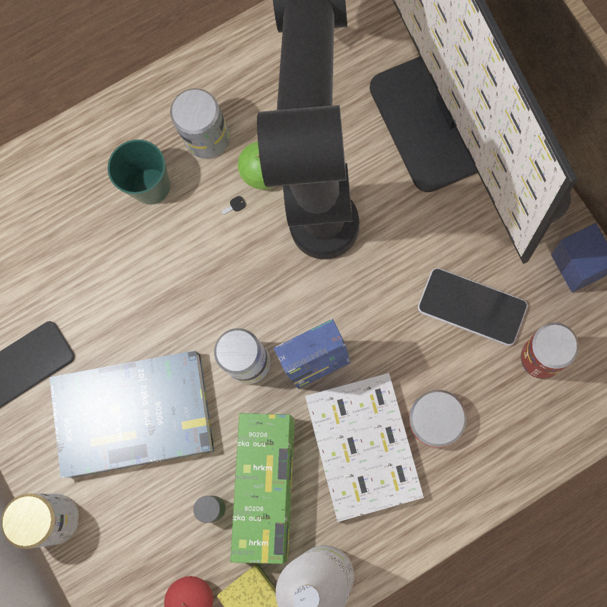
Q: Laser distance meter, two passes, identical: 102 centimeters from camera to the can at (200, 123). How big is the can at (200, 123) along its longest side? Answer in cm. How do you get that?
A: Depth = 102.0 cm (given)
Endpoints: (184, 91), (216, 156)
Apparent size = sqrt((216 - 184)^2 + (156 - 91)^2) = 72 px
Focal length ≈ 910 px
Actual size = depth * apparent size / focal length = 102.0 * 72 / 910 = 8.1 cm
